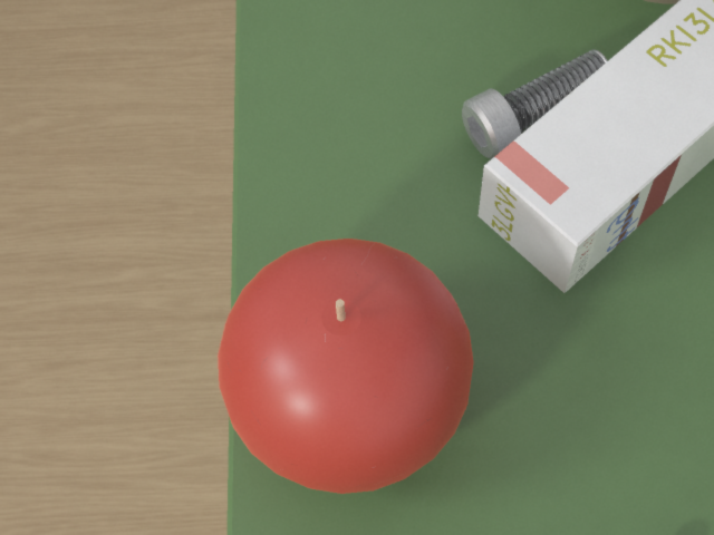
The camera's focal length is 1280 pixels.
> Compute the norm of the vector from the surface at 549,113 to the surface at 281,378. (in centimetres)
approx. 14.7 cm
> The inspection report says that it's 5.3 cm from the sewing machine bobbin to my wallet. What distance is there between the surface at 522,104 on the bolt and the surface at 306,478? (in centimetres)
approx. 17.1 cm
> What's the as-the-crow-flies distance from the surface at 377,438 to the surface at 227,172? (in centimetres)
approx. 91.4 cm
